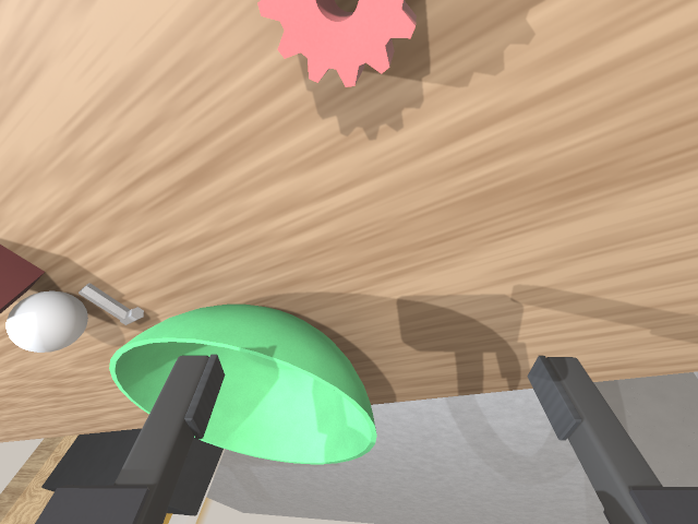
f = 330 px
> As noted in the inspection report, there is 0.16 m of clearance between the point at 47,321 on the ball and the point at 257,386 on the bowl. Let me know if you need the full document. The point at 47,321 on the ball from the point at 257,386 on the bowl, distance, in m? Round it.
0.16 m.
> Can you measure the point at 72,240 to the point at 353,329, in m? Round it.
Approximately 0.2 m.
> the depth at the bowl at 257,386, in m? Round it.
Approximately 0.29 m.
